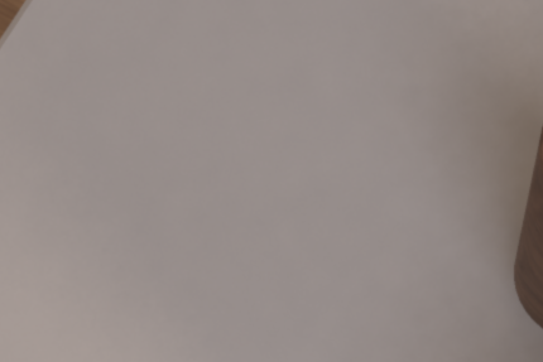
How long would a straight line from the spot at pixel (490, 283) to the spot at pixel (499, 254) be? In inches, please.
~0.3 inches

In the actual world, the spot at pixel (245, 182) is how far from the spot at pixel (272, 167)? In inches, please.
~0.3 inches

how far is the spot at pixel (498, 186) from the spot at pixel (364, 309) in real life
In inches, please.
~1.6 inches

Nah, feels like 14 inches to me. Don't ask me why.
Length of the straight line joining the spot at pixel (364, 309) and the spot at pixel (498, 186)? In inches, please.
~1.6 inches

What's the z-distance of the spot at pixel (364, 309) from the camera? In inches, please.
~18.4 inches

